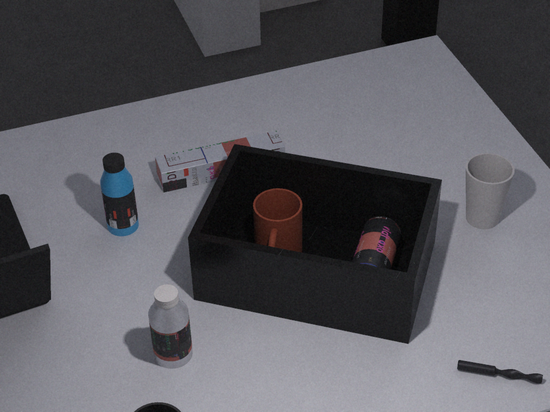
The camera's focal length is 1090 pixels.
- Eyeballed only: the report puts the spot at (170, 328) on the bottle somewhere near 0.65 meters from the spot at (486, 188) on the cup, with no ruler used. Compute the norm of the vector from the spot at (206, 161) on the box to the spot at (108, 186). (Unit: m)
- 0.18 meters
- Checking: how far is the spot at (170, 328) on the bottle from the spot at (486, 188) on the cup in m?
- 0.49 meters
